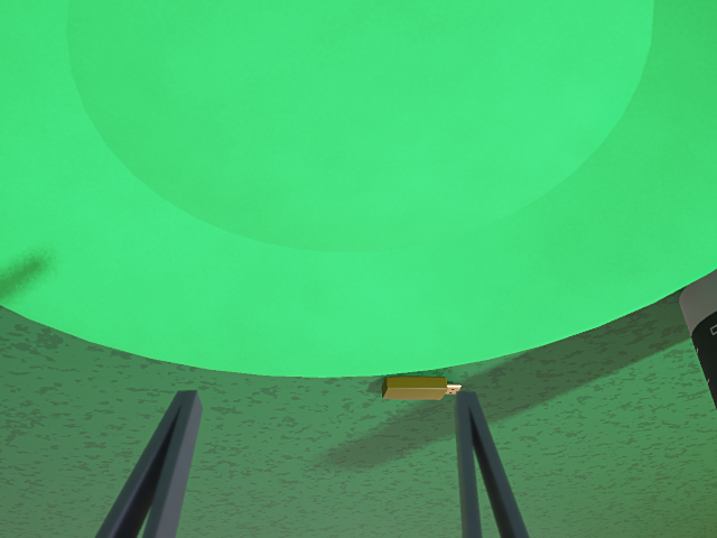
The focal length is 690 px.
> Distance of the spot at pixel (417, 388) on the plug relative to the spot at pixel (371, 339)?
7.7 cm.
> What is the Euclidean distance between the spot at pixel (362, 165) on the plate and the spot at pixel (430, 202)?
2.5 cm.
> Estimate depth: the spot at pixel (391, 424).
35.1 cm.
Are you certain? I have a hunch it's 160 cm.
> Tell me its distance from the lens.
35.1 cm.
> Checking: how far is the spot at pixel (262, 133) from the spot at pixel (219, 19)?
3.3 cm.
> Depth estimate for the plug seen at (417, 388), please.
29.8 cm.
